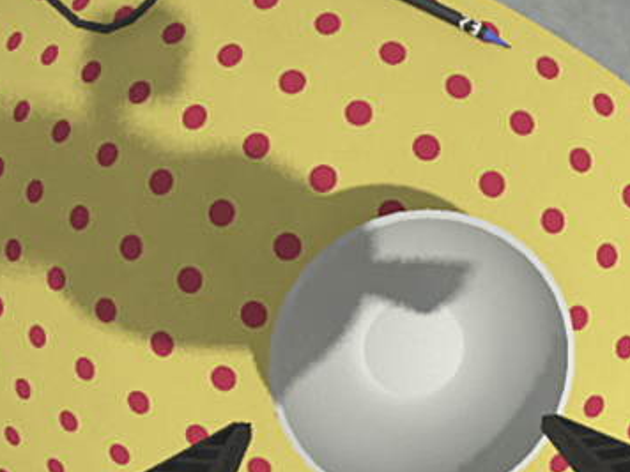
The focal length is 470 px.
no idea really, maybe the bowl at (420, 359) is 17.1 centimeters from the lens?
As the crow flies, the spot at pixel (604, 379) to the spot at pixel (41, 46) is 37.5 centimeters.
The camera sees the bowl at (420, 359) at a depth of 21.4 centimeters.
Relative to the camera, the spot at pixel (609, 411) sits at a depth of 20.9 centimeters.
